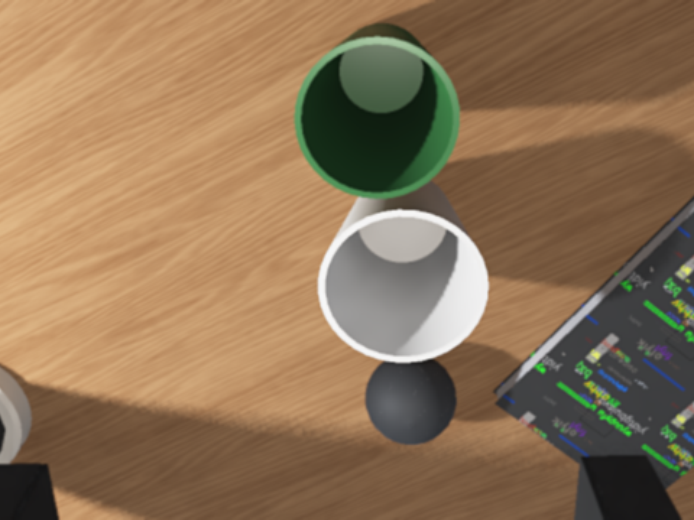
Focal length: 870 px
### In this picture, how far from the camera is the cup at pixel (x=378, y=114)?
19.3 inches

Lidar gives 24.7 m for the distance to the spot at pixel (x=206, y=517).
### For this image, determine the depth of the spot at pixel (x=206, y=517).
I think there's been a mix-up: it looks like 24.7 inches, not 24.7 m.

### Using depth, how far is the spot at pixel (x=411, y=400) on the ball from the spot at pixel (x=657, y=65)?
9.2 inches

